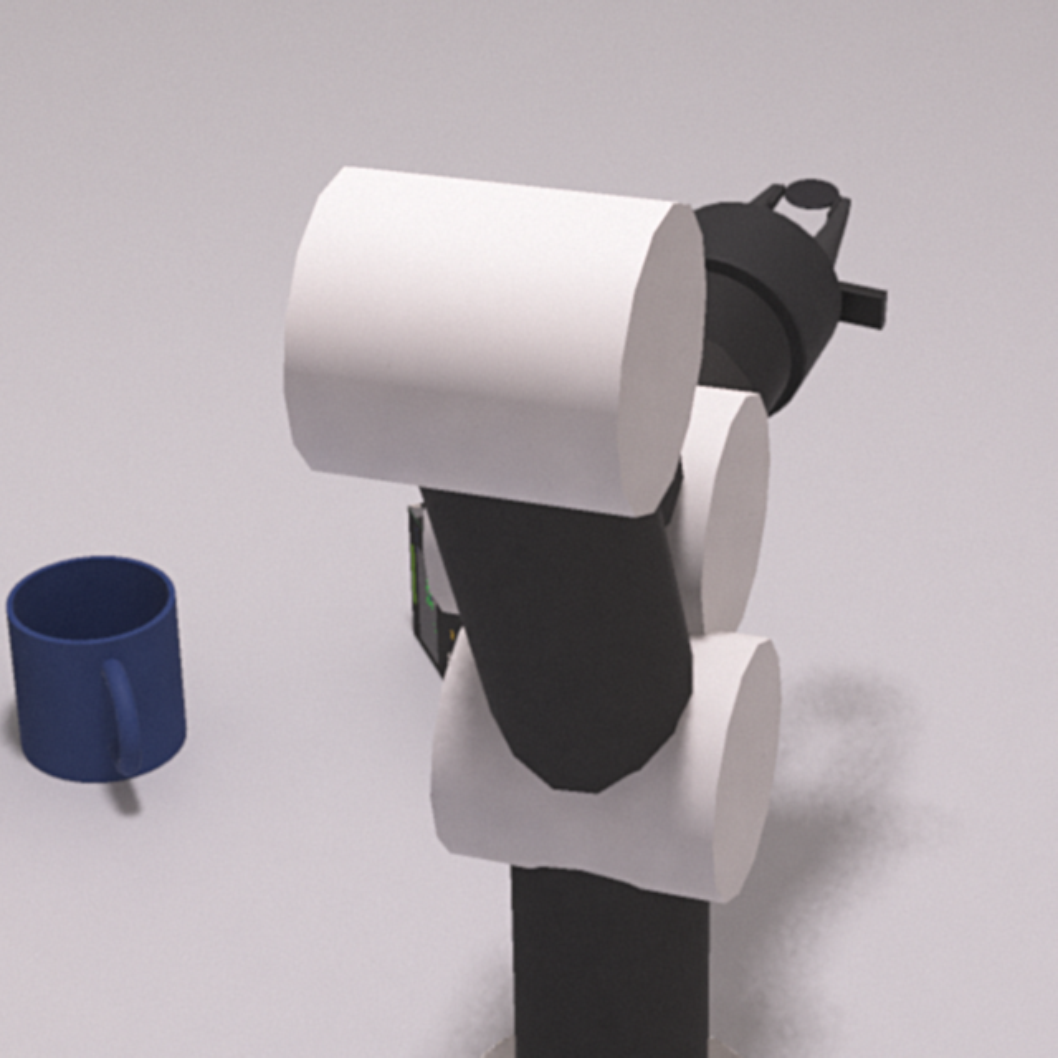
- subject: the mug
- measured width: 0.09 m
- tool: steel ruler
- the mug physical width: 0.09 m.
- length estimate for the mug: 0.13 m.
